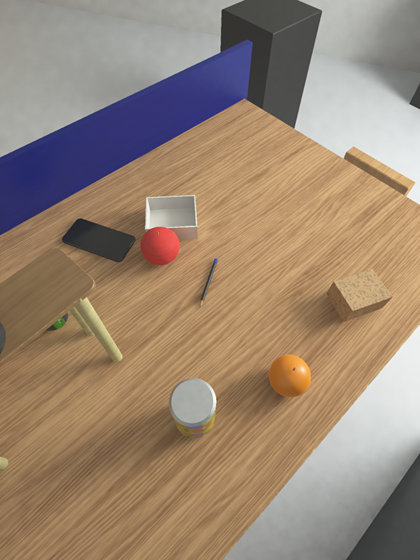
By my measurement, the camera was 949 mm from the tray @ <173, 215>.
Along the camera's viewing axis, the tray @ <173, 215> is 949 mm out.
